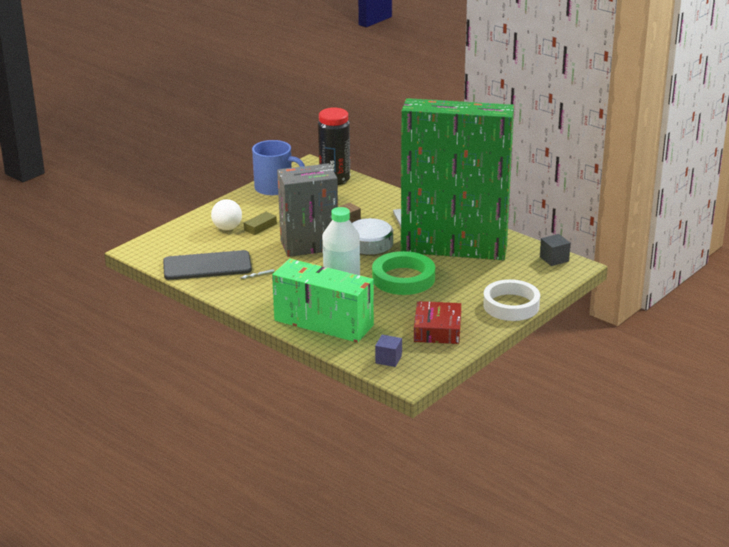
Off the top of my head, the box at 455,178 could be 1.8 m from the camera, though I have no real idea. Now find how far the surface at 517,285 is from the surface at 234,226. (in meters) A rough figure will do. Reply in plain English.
It comes to 0.6 m.
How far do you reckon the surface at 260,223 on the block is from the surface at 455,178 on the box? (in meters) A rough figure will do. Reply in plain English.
Somewhere around 0.4 m.
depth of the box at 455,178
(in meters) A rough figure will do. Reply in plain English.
Around 2.4 m.
